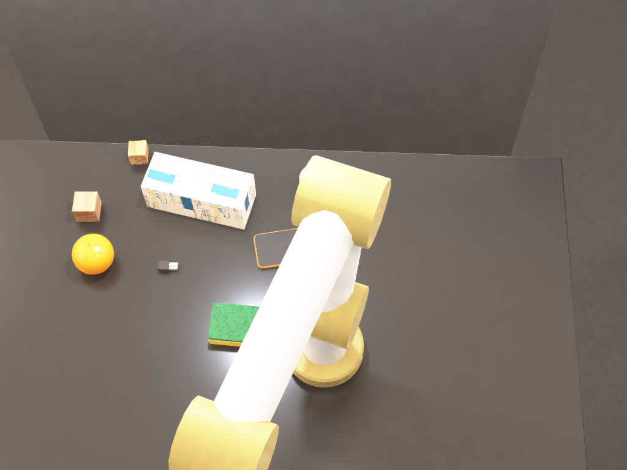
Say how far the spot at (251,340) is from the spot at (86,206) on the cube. 64 cm
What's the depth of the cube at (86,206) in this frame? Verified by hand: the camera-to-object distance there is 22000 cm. Roughly 181 cm. The 22000 cm figure must have the wrong number or unit.
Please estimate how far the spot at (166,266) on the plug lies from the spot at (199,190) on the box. 15 cm
